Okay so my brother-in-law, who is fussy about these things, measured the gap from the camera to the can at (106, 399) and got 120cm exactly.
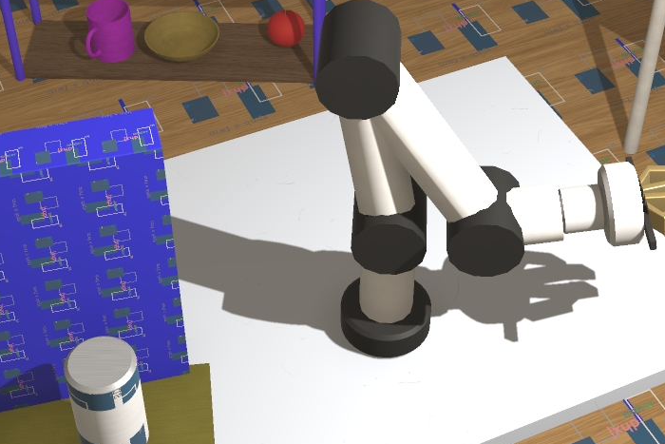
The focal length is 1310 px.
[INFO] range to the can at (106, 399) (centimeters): 120
